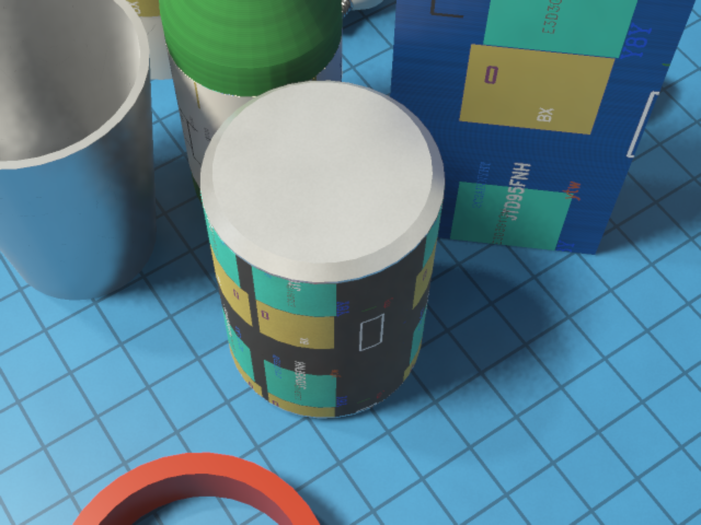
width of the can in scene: 6.9 centimetres
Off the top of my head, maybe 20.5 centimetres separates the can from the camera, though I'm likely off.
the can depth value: 32 centimetres
